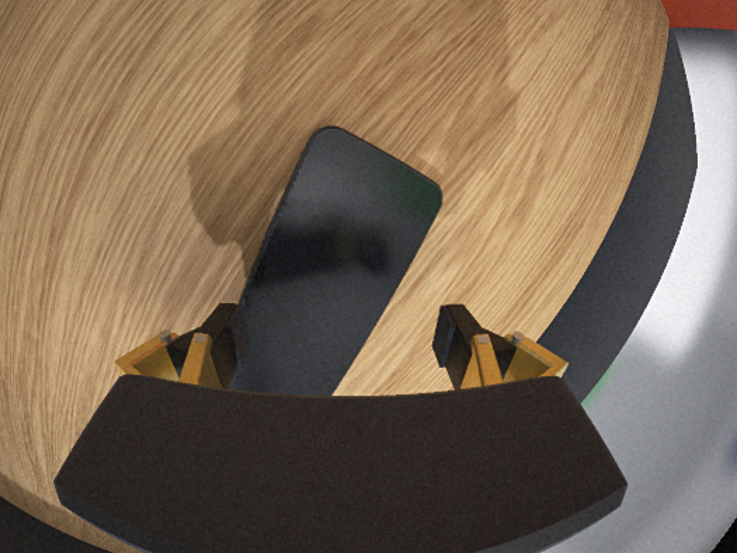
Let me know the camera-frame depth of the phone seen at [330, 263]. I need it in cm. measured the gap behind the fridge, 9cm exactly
The range from the camera to the phone seen at [330, 263] is 13.9cm.

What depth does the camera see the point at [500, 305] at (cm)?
The camera is separated from the point at [500, 305] by 20.9cm.

